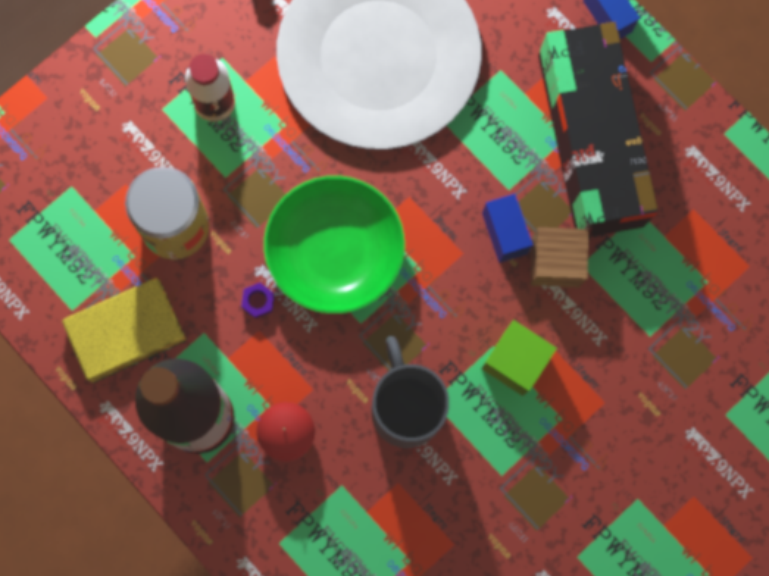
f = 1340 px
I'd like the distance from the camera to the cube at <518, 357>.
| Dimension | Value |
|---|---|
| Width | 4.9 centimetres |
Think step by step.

Physical span = 4.9 cm (given)
Endpoints: (498, 345), (540, 372)
Span in pixels = sqrt((540 - 498)^2 + (372 - 345)^2) = 50 px
Depth = focal length * physical span / span in pixels = 1340 * 4.9 / 50 = 131.3 cm
